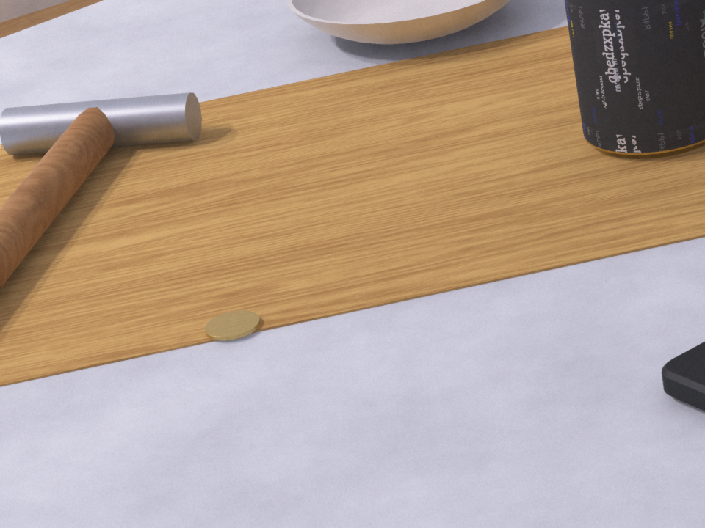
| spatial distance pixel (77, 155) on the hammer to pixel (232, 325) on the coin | 0.218 meters |
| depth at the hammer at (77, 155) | 1.202 meters |
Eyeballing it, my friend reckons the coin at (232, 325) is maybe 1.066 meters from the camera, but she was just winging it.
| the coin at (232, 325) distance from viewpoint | 1.024 meters |
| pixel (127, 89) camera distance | 1.349 meters |
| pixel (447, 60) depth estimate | 1.295 meters |
